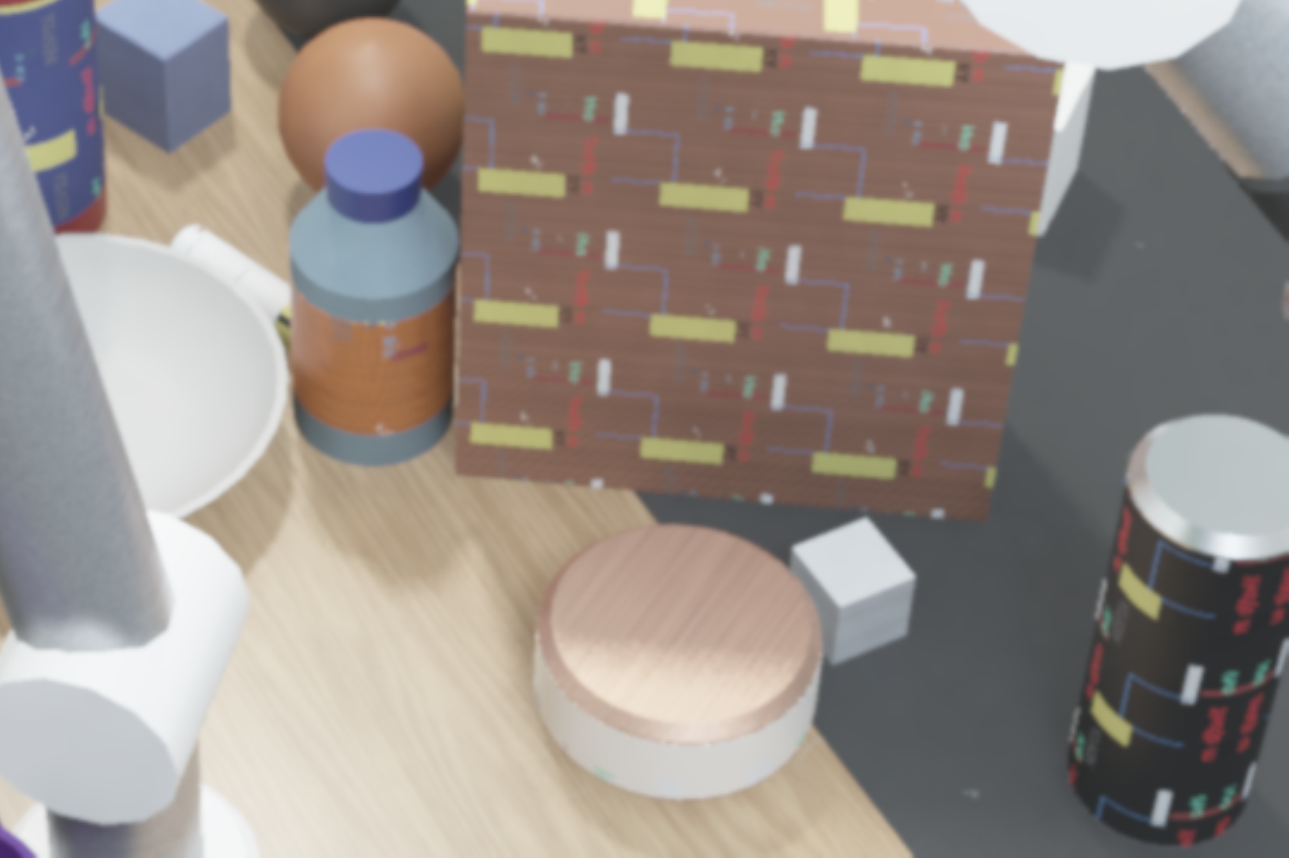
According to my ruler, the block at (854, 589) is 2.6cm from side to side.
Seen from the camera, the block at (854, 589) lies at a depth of 90.2cm.
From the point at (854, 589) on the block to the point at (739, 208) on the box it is 10.7cm.
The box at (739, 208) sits 88.5cm from the camera.
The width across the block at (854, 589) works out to 2.6cm.
